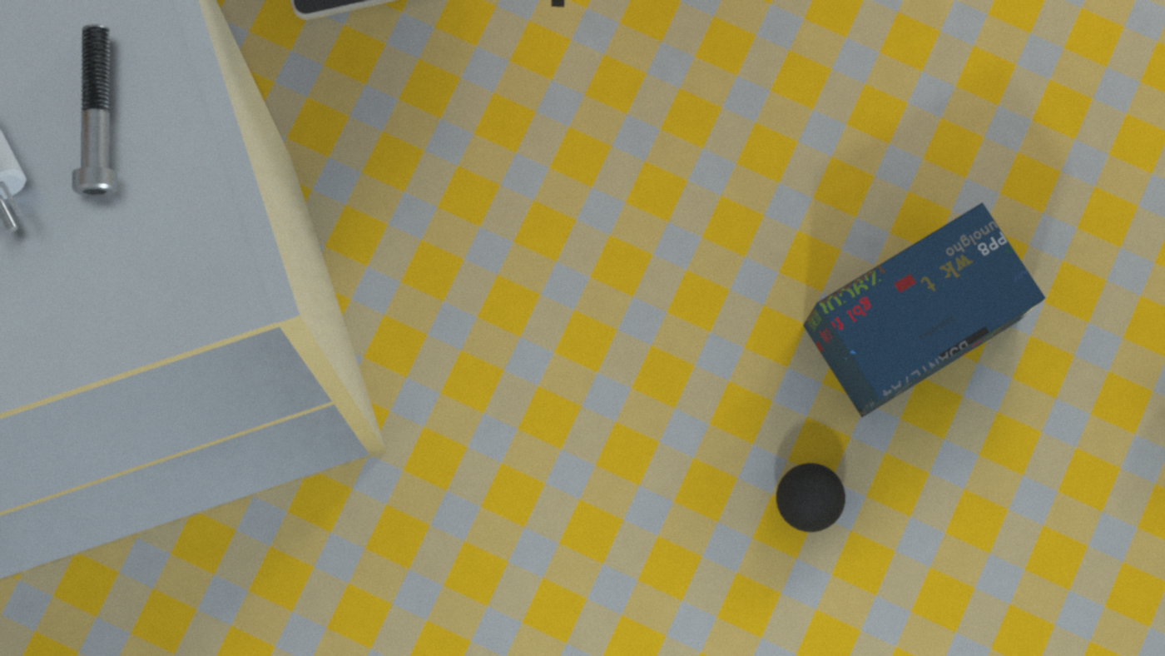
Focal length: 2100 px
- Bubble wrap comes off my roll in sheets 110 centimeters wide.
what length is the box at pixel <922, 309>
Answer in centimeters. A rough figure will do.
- ~13 centimeters.
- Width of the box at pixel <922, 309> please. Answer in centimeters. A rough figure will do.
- ~7 centimeters.
